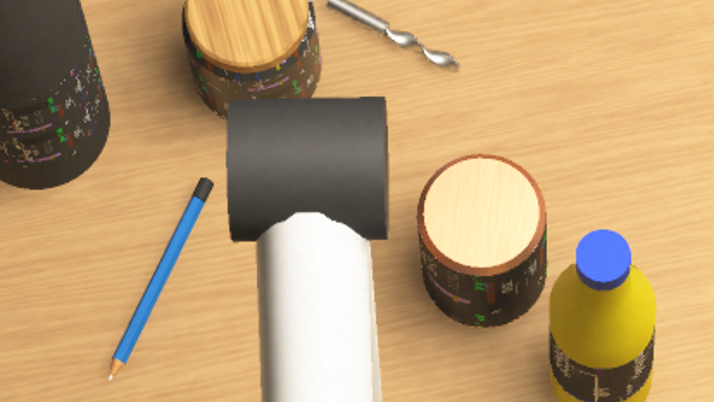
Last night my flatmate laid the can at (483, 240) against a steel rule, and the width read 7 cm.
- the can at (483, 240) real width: 7 cm
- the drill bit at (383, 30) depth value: 276 cm
